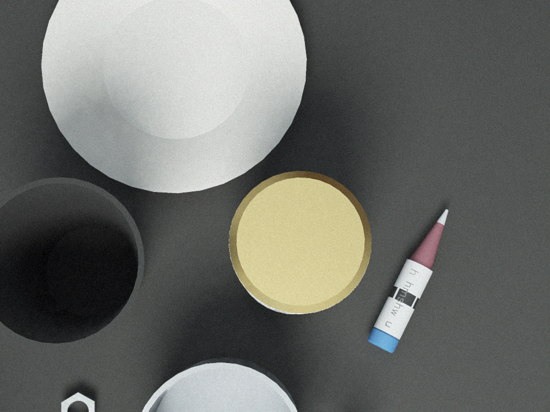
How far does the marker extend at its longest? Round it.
Around 9 centimeters long.
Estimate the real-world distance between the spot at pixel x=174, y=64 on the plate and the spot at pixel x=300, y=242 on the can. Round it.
I'd say 18 centimeters.
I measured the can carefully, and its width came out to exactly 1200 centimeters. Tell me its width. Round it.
Roughly 7 centimeters. The 1200 centimeters figure must have the wrong number or unit.
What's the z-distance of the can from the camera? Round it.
57 centimeters, roughly.
